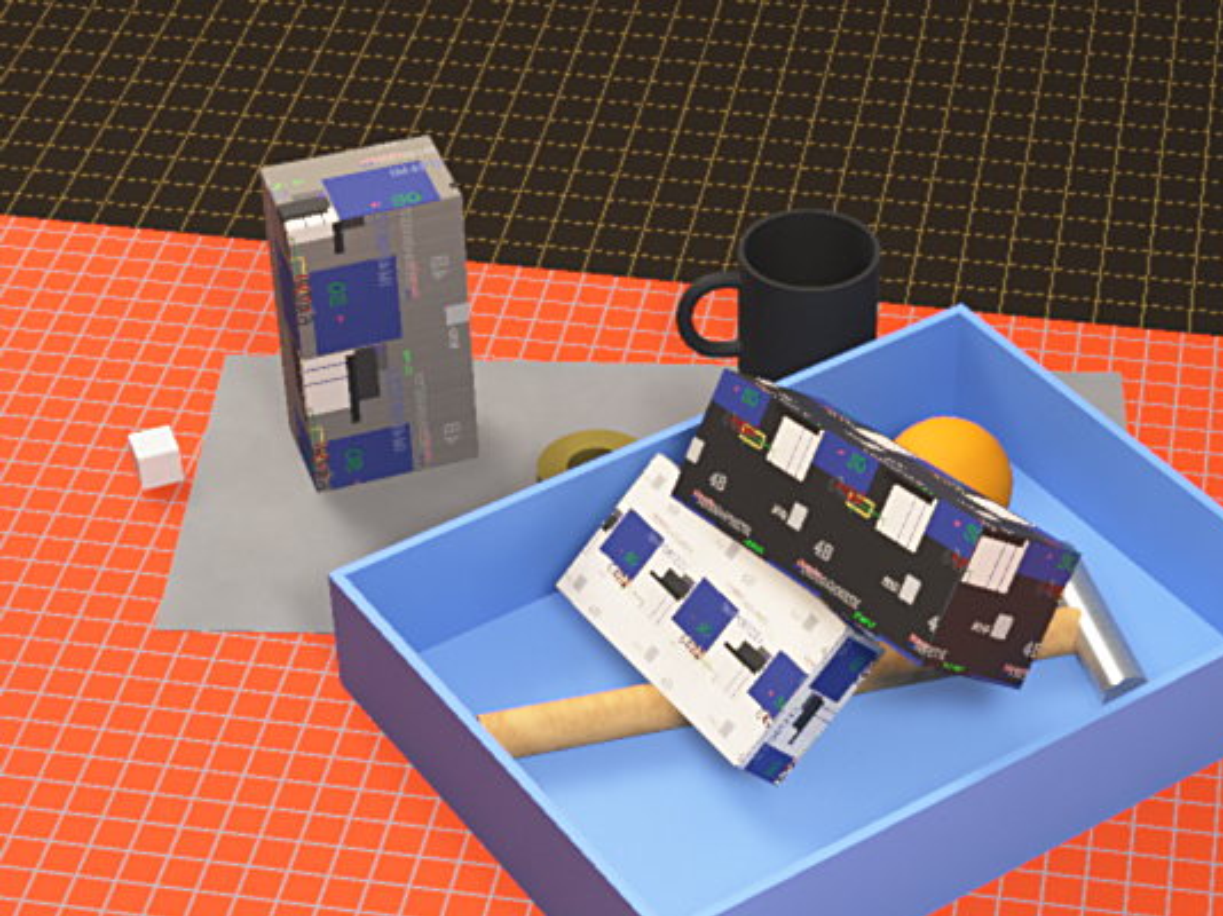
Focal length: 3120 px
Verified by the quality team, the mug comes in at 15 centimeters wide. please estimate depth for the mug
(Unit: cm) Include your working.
Actual size ~ 15.0 cm (your figure)
Edge pixels: (681, 338), (879, 254)
Size in the image = sqrt((879 - 681)**2 + (338 - 254)**2) = 215 px
Depth = focal length * actual size / size in the image = 3120 * 15.0 / 215 = 217.7 cm
